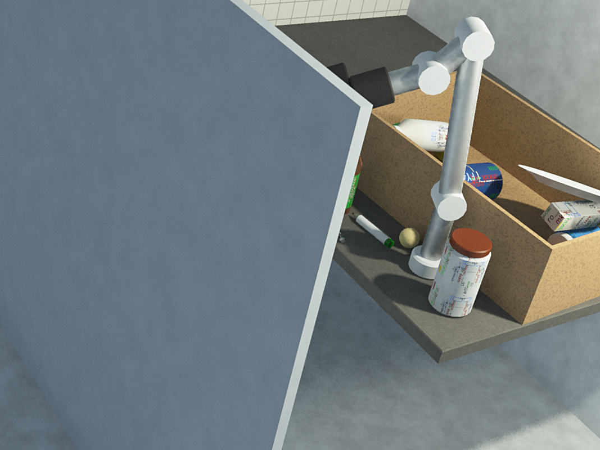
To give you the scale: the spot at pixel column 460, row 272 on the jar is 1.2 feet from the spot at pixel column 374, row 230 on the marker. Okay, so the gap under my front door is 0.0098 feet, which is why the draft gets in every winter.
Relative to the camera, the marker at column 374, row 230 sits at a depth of 9.4 feet.
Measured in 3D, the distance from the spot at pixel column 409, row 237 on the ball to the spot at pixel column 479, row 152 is 2.3 feet.
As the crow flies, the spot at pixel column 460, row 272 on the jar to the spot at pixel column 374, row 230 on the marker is 1.2 feet.
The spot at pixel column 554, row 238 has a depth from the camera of 9.5 feet.
